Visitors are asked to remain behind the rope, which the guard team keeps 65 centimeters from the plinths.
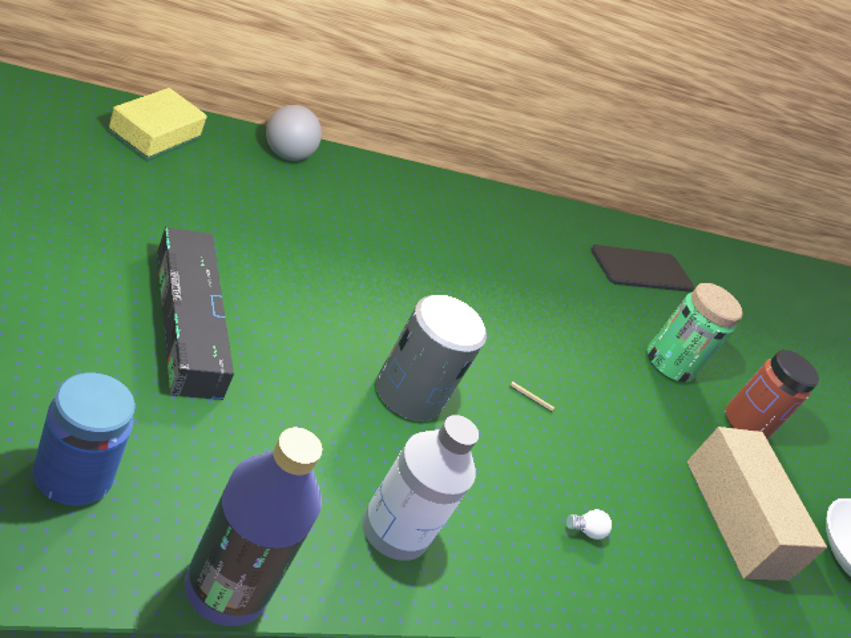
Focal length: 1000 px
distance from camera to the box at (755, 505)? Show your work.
Physical span ≈ 8.8 cm
Edge pixels: (717, 524), (790, 483)
Span in the image = √((790 − 717)² + (524 − 483)²) = 84 px
Distance from the camera = focal length × physical span / span in the image = 1000 × 8.8 / 84 = 104.8 cm
